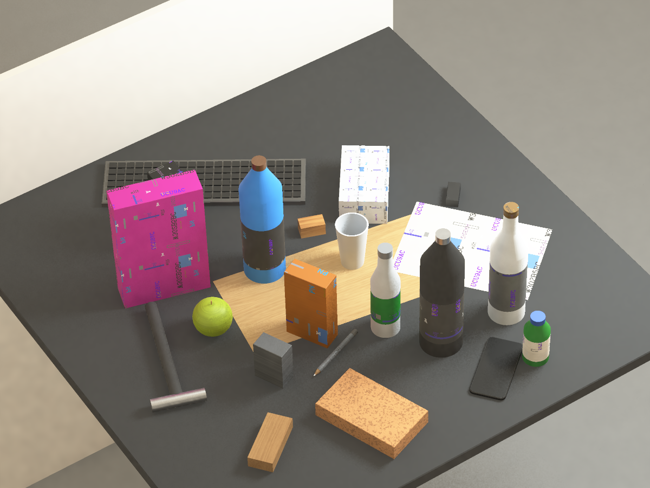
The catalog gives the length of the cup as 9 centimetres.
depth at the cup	380 centimetres
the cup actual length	9 centimetres
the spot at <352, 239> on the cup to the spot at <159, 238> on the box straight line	30 centimetres
